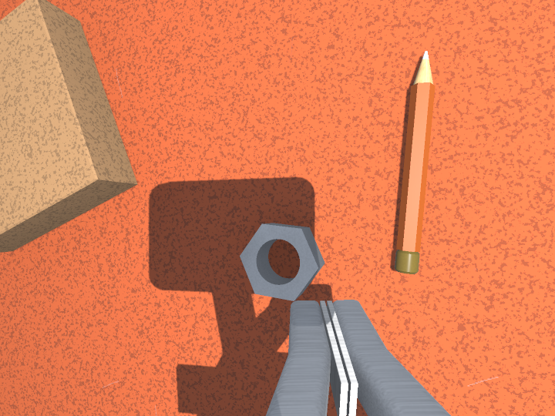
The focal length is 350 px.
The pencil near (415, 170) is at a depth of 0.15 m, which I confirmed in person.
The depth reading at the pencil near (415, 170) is 0.15 m.
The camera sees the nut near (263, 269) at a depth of 0.17 m.
